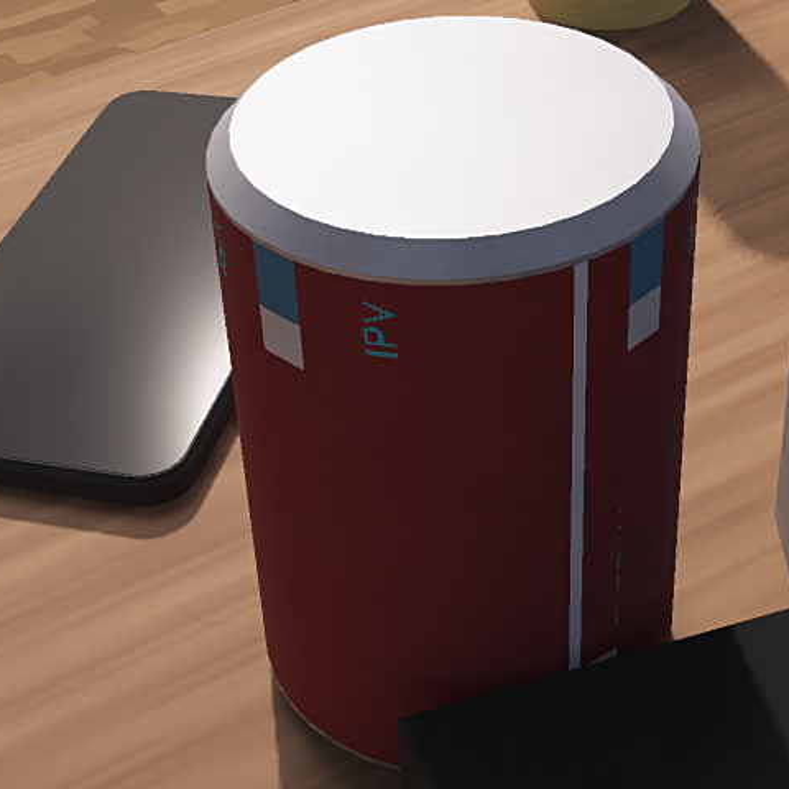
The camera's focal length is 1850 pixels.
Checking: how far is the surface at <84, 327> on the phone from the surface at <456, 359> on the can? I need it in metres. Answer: 0.175 m
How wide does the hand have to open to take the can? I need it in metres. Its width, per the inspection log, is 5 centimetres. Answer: 0.05 m
